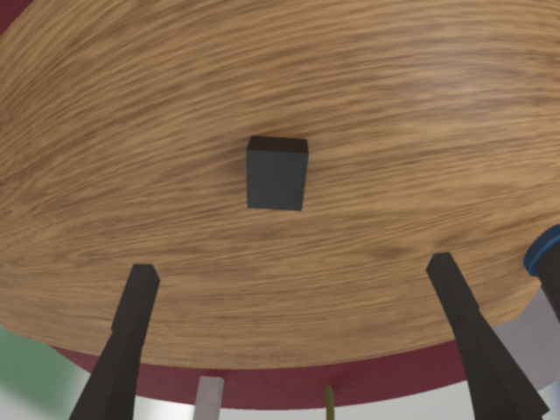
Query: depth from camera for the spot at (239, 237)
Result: Somewhere near 10.7 inches.
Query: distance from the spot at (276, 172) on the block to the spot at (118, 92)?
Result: Approximately 5.6 inches.
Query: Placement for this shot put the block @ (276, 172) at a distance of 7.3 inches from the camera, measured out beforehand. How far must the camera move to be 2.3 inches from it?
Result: That comes to 5 inches.
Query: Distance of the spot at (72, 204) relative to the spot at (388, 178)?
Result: 12.1 inches
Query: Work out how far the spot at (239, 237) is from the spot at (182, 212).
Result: 2.2 inches
